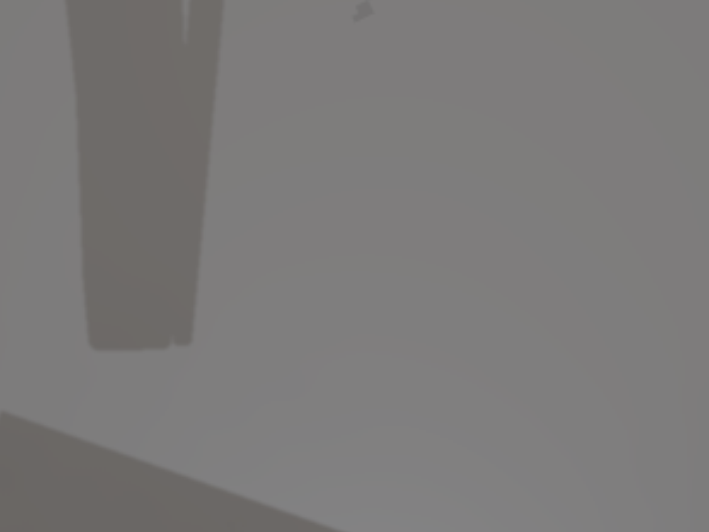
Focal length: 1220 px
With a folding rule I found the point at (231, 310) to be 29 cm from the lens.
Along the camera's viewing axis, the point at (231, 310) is 29 cm out.
